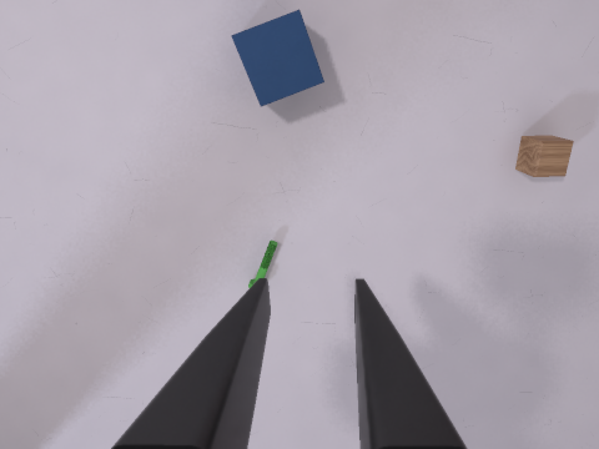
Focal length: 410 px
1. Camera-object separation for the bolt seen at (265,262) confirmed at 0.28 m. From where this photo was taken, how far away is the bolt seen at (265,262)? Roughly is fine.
0.28 m
